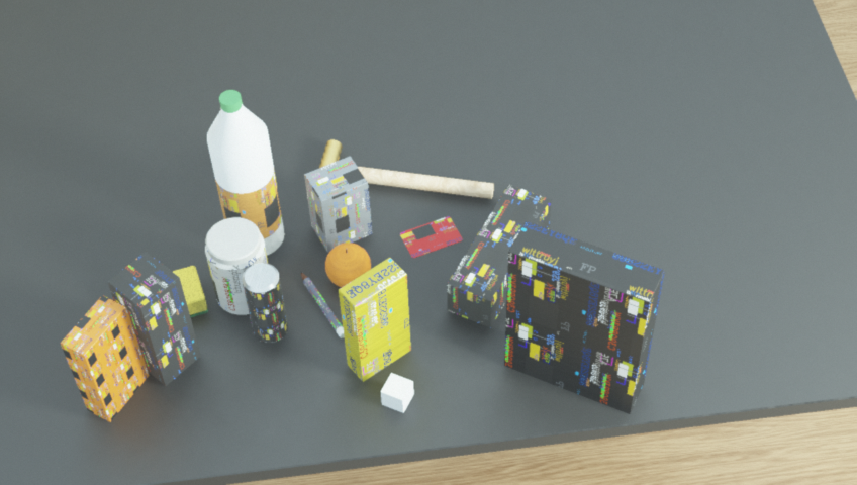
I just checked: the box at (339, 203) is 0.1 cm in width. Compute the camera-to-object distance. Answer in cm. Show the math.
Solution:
0.1 cm can't be right, so I'll go by the picture.
Real span: about 10.1 cm
Edge pixels: (310, 215), (368, 192)
Span in pixels = sqrt((368 - 310)^2 + (215 - 192)^2) = 62 px
Focal length: about 1390 px
Distance from the camera = focal length * real span / span in pixels = 1390 * 10.1 / 62 = 226.4 cm
